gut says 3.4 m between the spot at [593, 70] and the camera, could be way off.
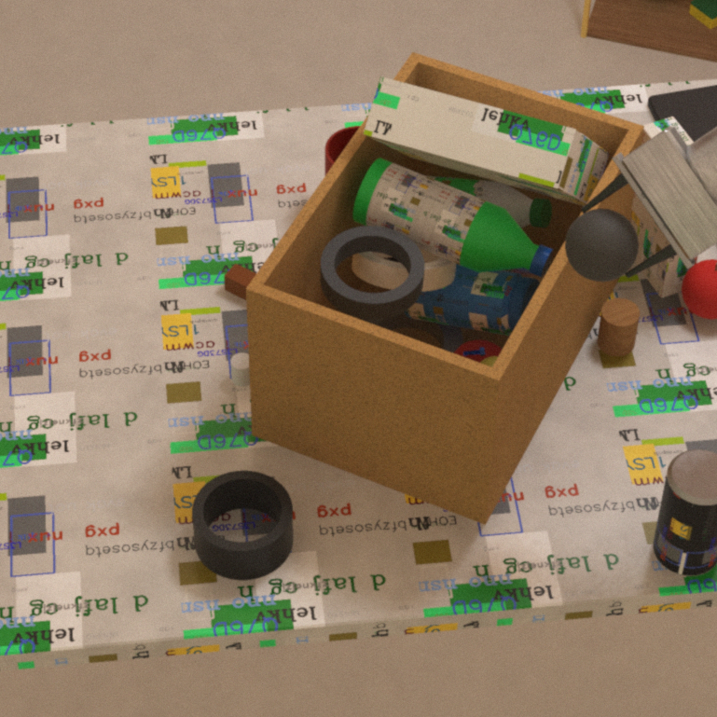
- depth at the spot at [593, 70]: 3.81 m
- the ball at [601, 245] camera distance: 1.88 m
